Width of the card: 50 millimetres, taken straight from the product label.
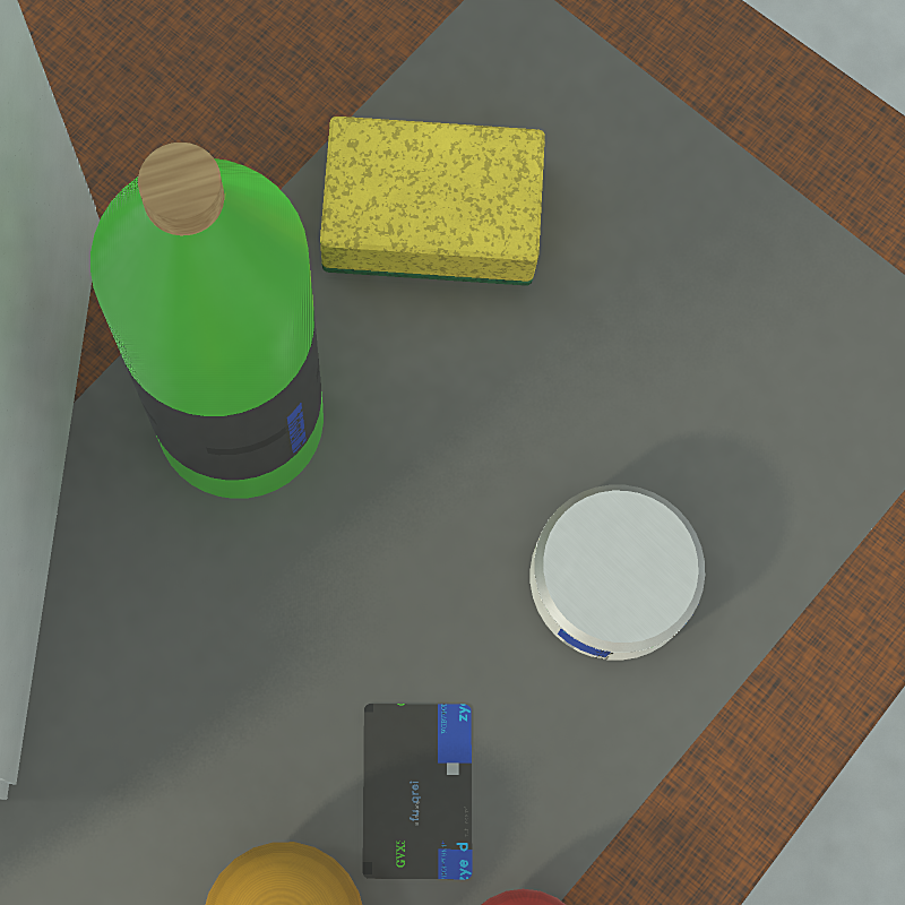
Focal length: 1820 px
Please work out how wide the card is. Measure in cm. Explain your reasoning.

Physical size = 5.0 cm (your figure)
Answer: 5.0 cm
